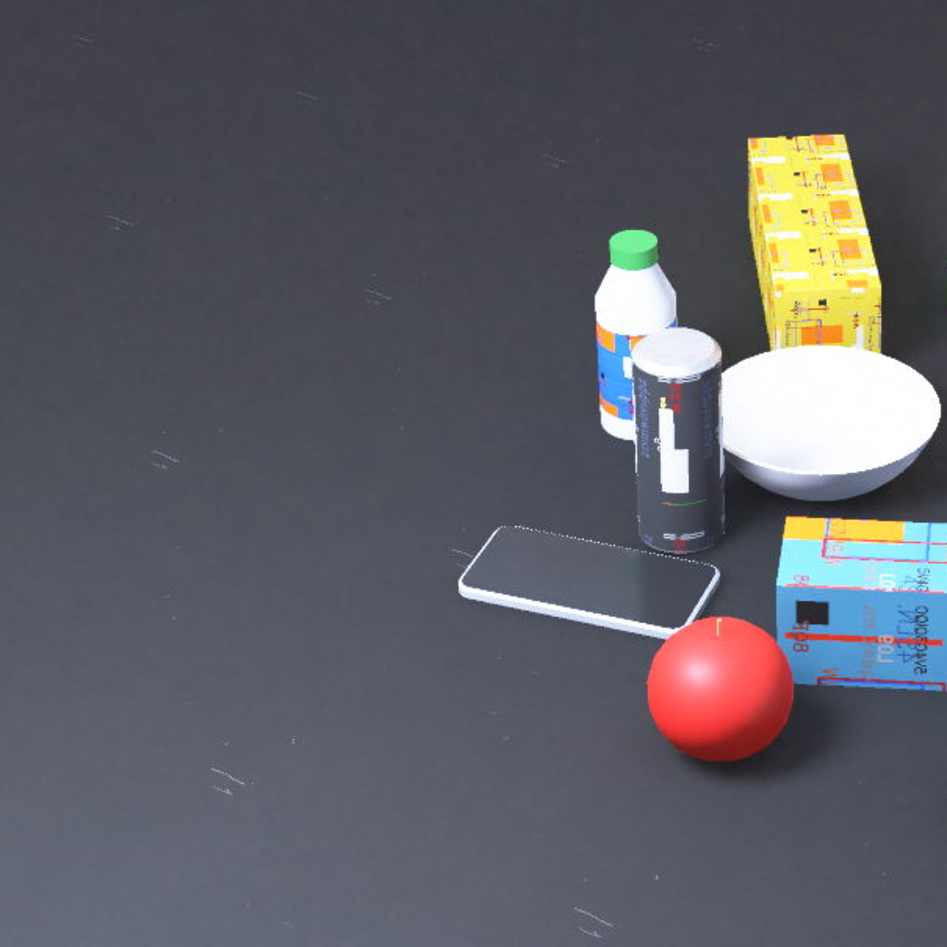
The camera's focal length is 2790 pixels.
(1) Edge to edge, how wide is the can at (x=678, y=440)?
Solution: 0.05 m
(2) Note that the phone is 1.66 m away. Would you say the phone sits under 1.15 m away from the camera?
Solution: Nope
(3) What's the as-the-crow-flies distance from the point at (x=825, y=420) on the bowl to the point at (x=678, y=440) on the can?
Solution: 0.18 m
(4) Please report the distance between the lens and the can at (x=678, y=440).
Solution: 1.65 m
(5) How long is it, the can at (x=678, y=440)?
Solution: 0.14 m
